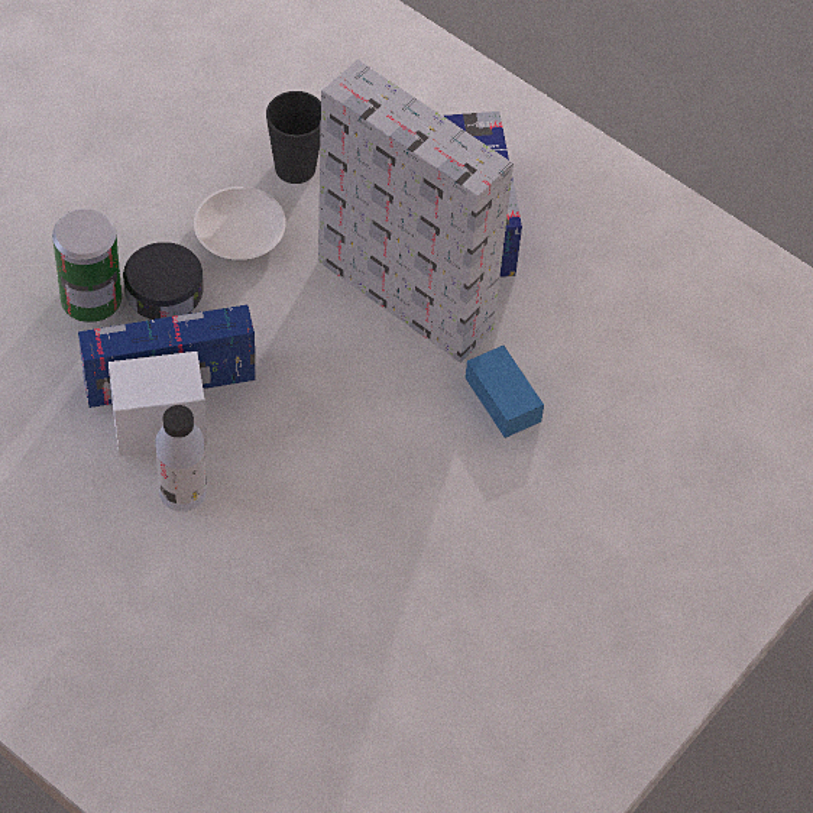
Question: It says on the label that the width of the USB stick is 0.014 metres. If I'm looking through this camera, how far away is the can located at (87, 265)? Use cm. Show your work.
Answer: True size ≈ 6.4 cm
Edge pixels: (56, 269), (118, 261)
Apparent size = sqrt((118 - 56)^2 + (269 - 261)^2) = 63 px
Focal length ≈ 2480 px
Distance = focal length * true size / apparent size = 2480 * 6.4 / 63 = 251.9 cm
